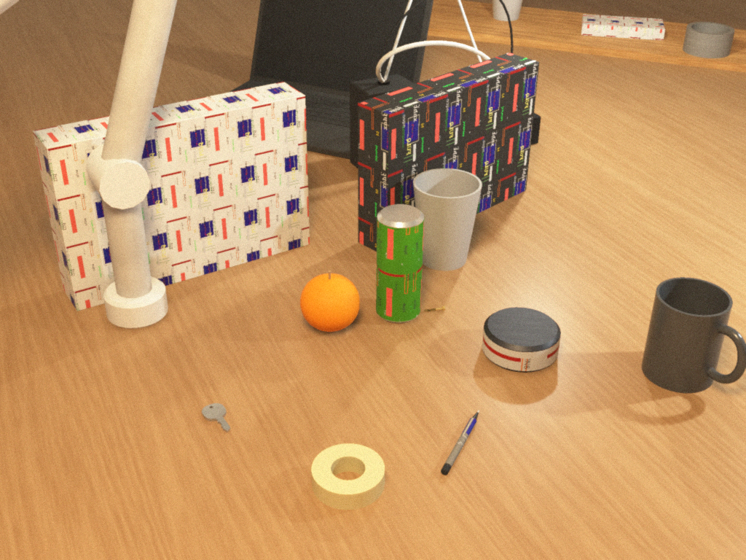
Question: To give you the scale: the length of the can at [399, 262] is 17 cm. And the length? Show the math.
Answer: True span: about 17.0 cm (your figure)
Answer: 17.0 cm
